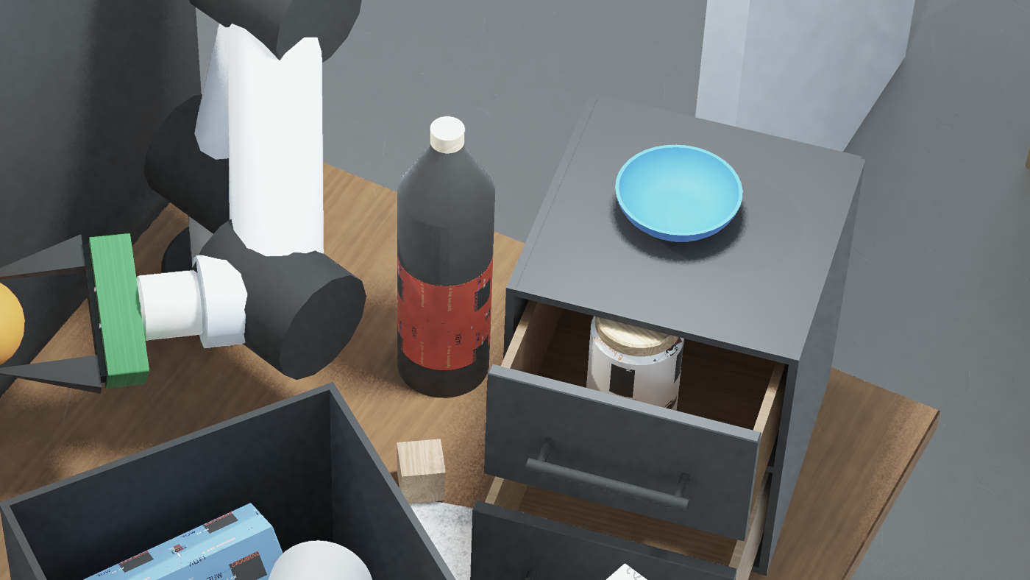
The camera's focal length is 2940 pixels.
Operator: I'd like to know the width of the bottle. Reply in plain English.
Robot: The physical width of the bottle comes out to 0.09 m.
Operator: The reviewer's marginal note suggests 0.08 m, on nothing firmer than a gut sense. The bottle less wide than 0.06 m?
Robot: nope
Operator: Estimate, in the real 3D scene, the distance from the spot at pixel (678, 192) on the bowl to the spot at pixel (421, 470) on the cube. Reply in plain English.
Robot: Taking depth into account, the spot at pixel (678, 192) on the bowl and the spot at pixel (421, 470) on the cube are 0.35 m apart.
